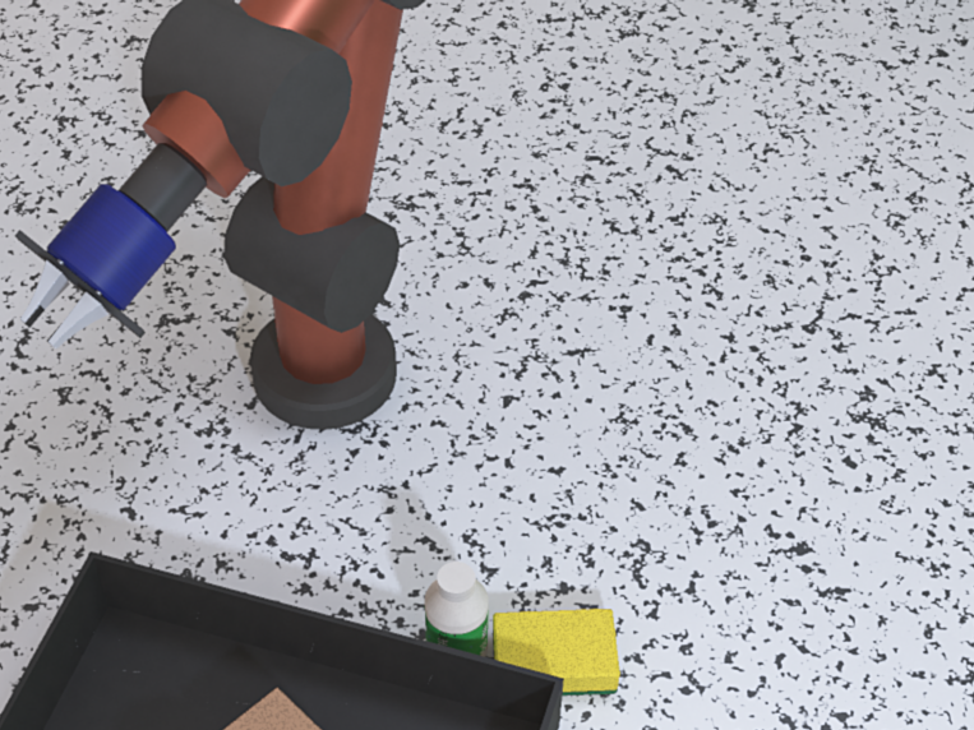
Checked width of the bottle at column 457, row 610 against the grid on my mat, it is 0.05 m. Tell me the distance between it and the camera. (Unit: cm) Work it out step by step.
True span ≈ 5.0 cm (from the question)
Edges: (425, 607), (487, 609)
Span in pixels = √((487 - 425)² + (609 - 607)²) = 62 px
Focal length ≈ 1650 px
Depth = focal length · true span / span in pixels = 1650 · 5.0 / 62 = 133.1 cm
